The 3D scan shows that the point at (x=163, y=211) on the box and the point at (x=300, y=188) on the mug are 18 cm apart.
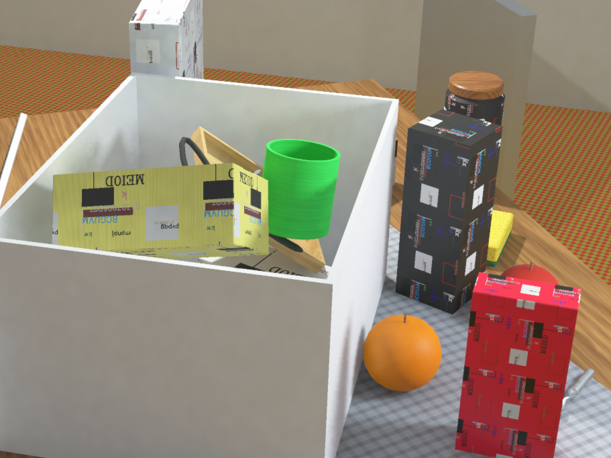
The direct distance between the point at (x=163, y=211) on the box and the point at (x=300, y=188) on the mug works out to 18 cm.
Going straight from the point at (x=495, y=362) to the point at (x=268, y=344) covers 27 cm.
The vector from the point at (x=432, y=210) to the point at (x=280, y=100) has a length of 26 cm.
